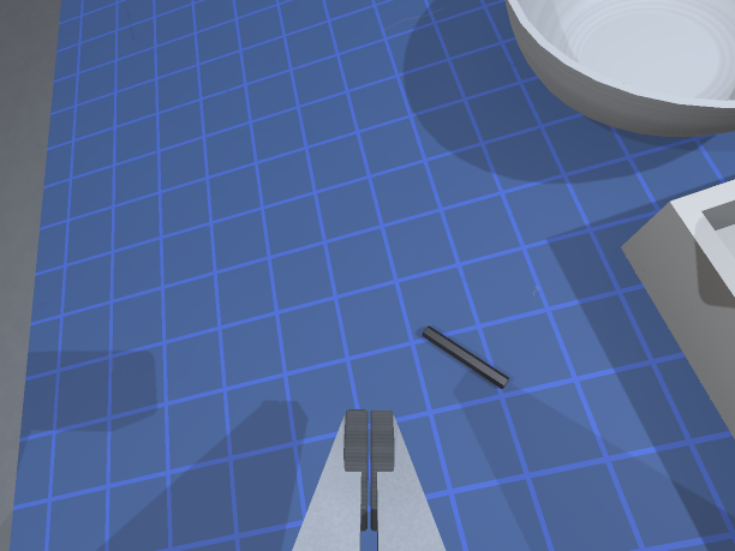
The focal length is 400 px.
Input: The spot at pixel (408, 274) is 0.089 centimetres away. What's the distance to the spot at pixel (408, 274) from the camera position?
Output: That 0.089 centimetres doesn't fit this picture. I'd estimate 18.9 centimetres.
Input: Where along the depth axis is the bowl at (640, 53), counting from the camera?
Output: 20.1 centimetres
